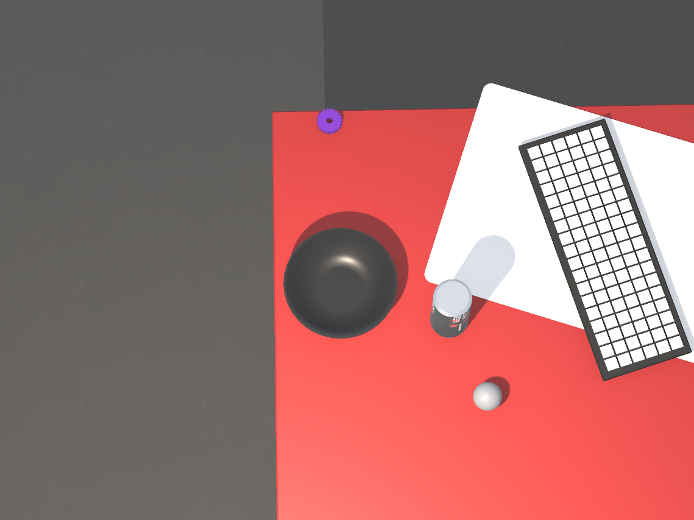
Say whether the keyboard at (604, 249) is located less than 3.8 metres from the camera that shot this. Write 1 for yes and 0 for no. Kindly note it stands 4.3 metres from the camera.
0

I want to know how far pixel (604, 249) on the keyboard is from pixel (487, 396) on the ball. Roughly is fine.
about 0.3 metres

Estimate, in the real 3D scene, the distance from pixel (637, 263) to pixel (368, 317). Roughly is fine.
about 0.5 metres

